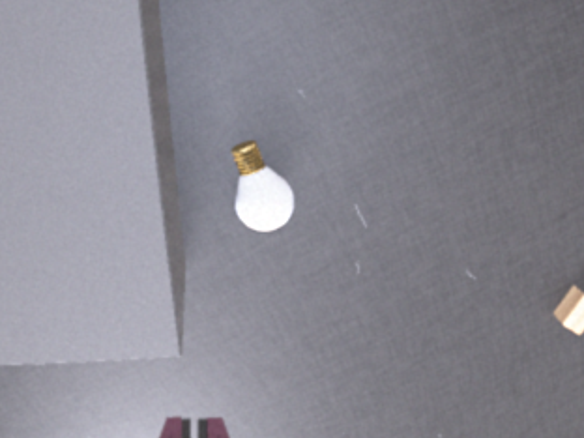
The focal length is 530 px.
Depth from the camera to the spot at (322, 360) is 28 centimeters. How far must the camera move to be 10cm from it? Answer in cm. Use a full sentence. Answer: Going by the figure you gave, it's 18cm.
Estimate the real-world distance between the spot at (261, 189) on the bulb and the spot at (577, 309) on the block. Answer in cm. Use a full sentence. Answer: The 3D distance between the spot at (261, 189) on the bulb and the spot at (577, 309) on the block comes to 20.5cm.
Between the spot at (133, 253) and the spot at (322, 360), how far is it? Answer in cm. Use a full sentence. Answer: The spot at (322, 360) and the spot at (133, 253) are 15.1cm apart.
